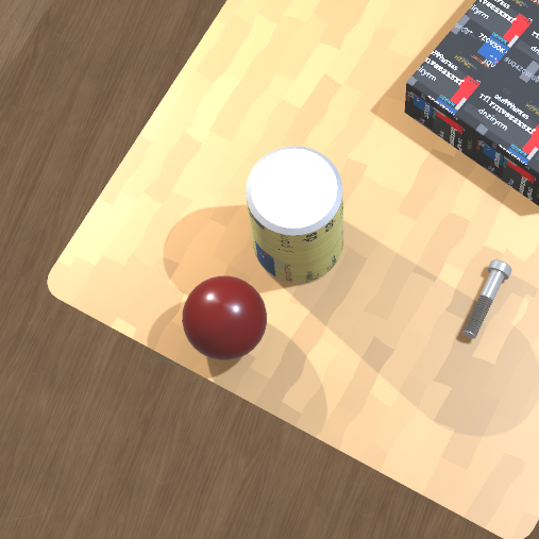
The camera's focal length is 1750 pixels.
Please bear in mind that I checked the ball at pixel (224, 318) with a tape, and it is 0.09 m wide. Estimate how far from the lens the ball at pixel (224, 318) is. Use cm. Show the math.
Real size = 9.0 cm, as given
Endpoints: (182, 317), (266, 317)
Apparent size = 266 - 182 = 84 px
Distance = focal length × real size / apparent size = 1750 × 9.0 / 84 = 187.5 cm
